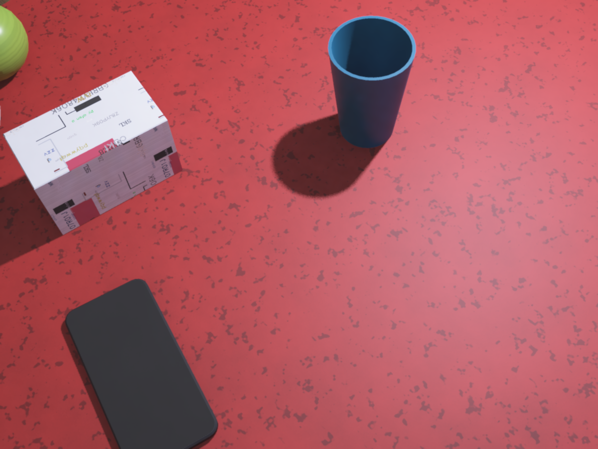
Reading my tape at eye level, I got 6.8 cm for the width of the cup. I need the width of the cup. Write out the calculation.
Physical span = 6.8 cm (as stated)
No estimate is needed, so the answer is 6.8 cm.
